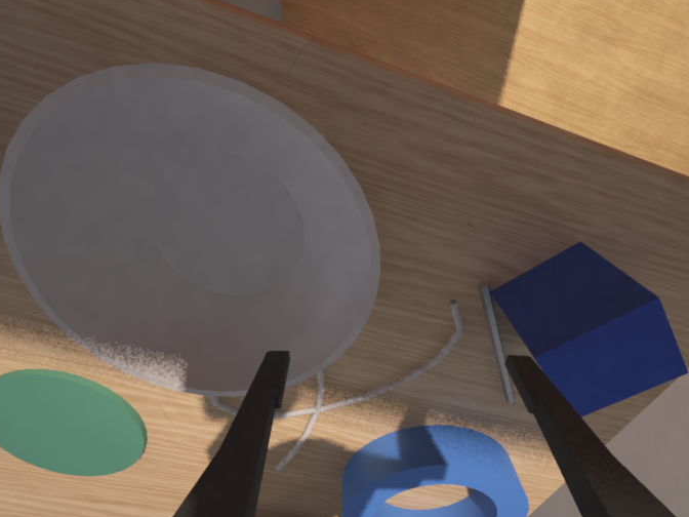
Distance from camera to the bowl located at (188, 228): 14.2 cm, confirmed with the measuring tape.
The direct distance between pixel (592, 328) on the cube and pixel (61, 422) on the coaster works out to 26.6 cm.
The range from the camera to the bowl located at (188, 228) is 14.2 cm.
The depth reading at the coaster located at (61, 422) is 19.7 cm.
